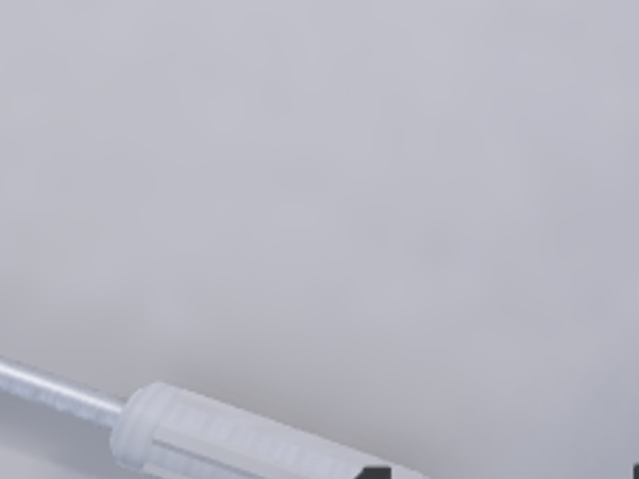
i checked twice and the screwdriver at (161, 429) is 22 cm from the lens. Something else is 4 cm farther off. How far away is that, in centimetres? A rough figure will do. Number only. 26
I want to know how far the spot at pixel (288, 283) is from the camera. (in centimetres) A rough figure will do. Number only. 24
